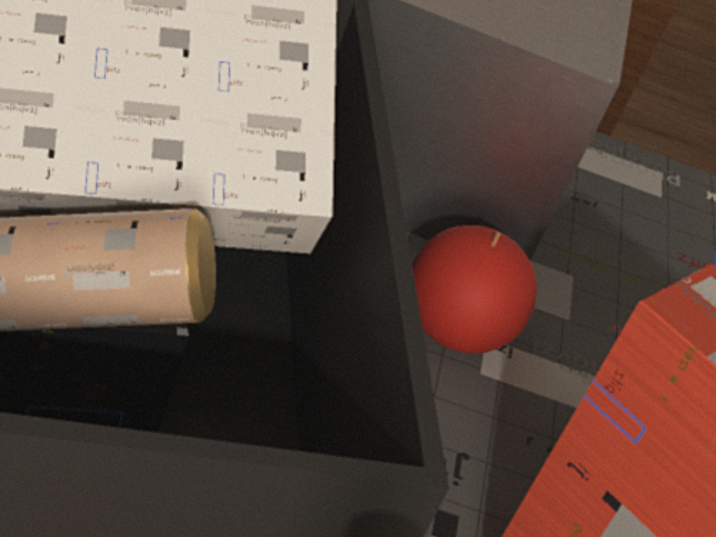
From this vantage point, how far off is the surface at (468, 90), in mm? Approx. 883 mm.
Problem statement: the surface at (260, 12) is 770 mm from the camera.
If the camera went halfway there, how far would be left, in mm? 385 mm.
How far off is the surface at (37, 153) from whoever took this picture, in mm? Approx. 718 mm.
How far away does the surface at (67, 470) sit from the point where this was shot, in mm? Approx. 568 mm.
